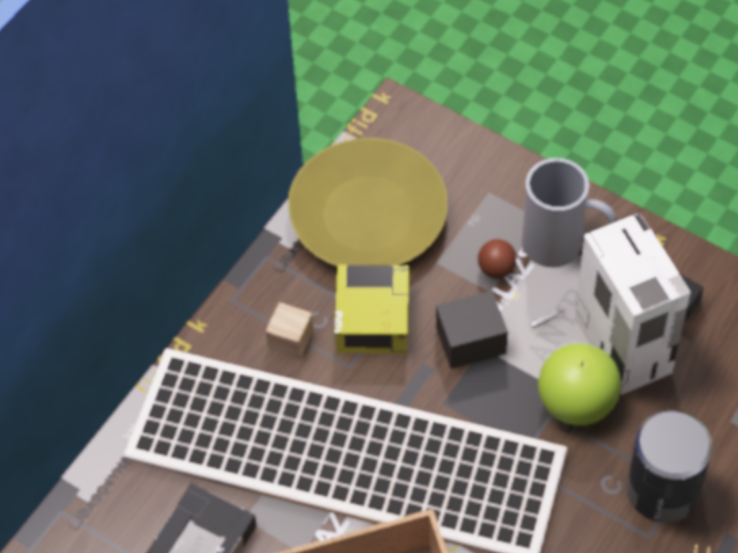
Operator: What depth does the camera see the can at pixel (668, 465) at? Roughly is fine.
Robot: roughly 1.9 m
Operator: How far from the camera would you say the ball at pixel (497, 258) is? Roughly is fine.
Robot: roughly 2.1 m
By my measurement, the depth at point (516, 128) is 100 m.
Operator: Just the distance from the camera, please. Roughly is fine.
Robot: Roughly 3.1 m. The 100 m figure must have the wrong number or unit.
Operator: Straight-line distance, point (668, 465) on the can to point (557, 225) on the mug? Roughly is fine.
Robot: roughly 0.3 m
